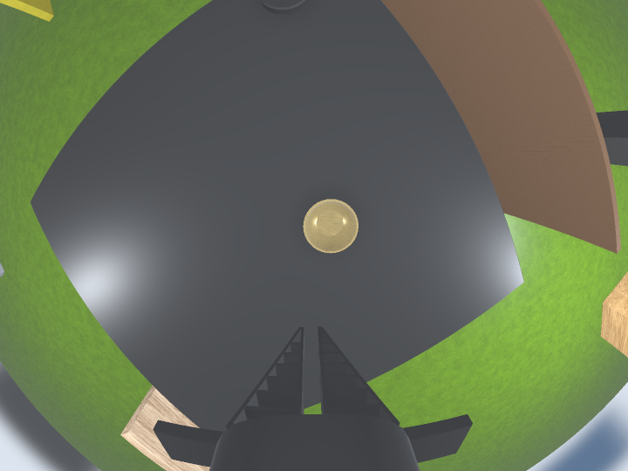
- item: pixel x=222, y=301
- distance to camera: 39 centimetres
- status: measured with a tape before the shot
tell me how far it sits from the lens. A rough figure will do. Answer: 39 centimetres
